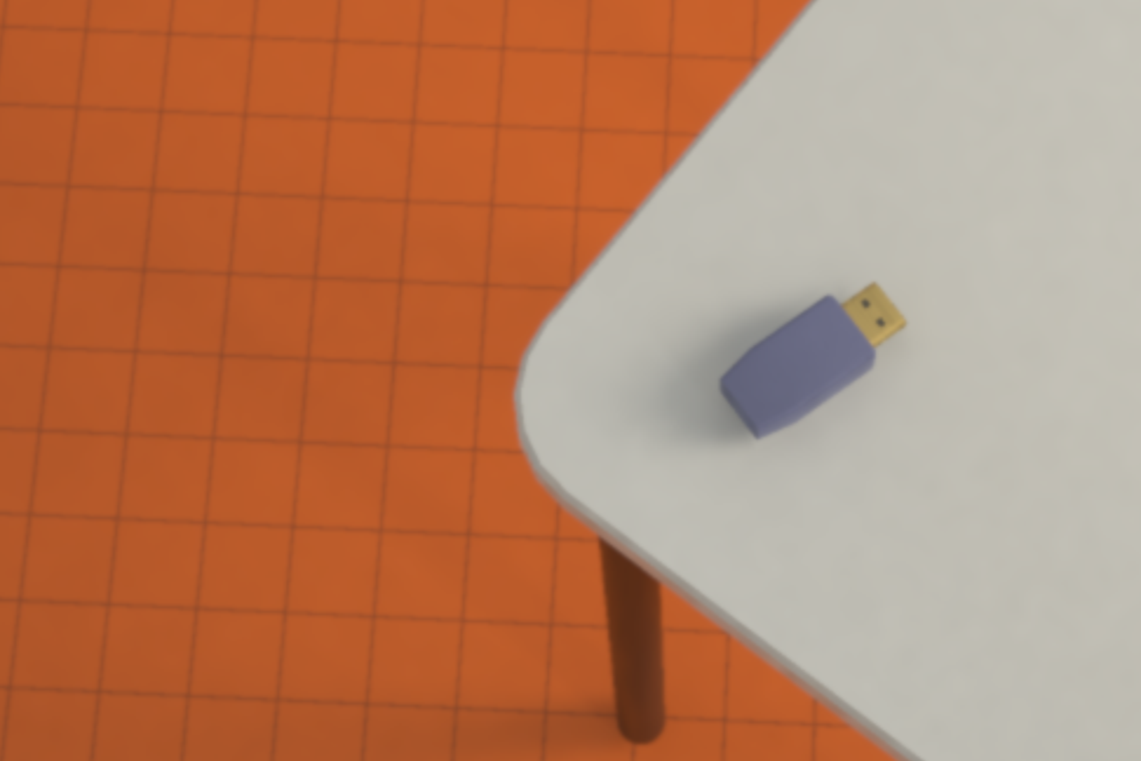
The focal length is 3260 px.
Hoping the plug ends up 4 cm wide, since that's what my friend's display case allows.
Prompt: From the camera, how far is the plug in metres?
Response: 0.473

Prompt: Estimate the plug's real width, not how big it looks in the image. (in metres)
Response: 0.012

